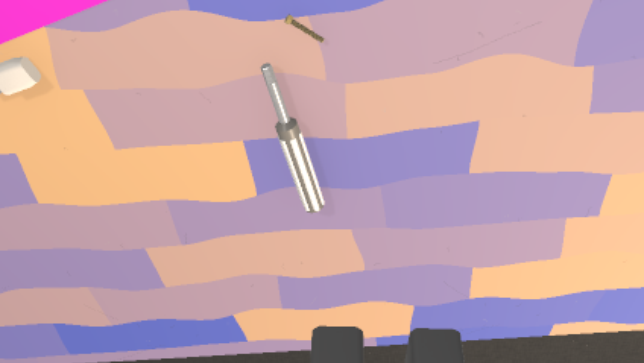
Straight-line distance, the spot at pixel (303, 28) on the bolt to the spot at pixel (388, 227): 16 cm.
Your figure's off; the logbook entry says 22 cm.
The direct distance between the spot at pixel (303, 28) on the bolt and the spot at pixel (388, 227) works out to 22 cm.
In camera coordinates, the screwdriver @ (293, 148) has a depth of 48 cm.
